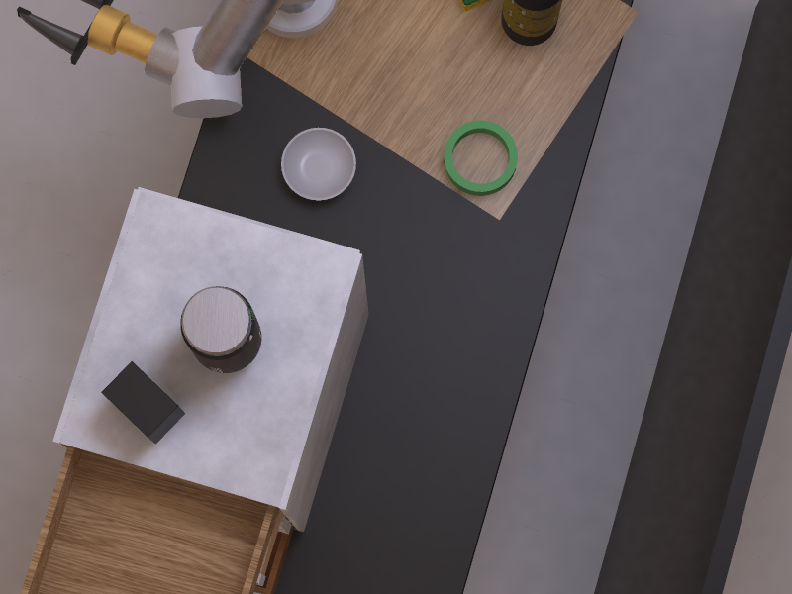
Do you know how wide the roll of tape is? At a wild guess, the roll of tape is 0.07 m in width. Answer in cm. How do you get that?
Distance ≈ 269.5 cm
Edges: (444, 157), (517, 157)
Size in the image = 517 - 444 = 73 px
Focal length ≈ 2040 px
Physical size = distance * size in the image / focal length = 269.5 * 73 / 2040 = 9.6 cm
